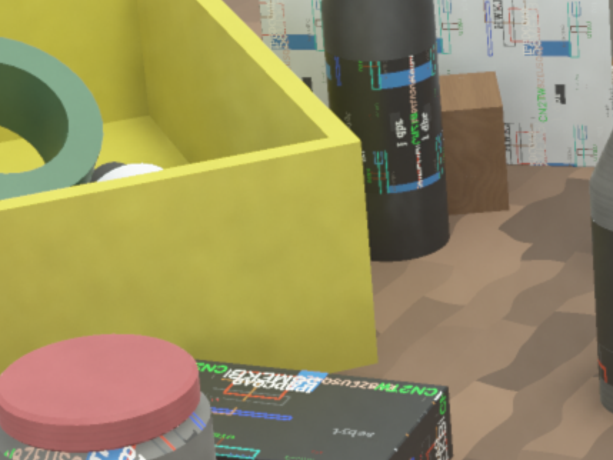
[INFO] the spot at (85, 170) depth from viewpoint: 5.6 ft
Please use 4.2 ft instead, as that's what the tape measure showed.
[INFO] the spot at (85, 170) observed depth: 4.2 ft
